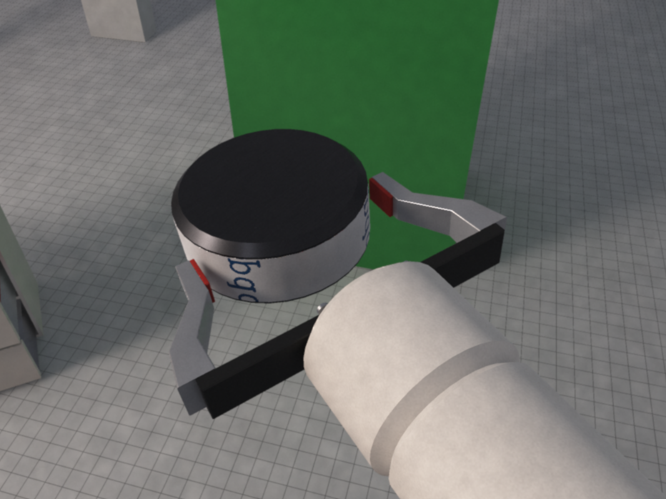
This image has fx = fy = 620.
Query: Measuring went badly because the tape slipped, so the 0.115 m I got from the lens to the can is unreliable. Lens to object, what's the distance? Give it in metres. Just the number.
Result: 0.249
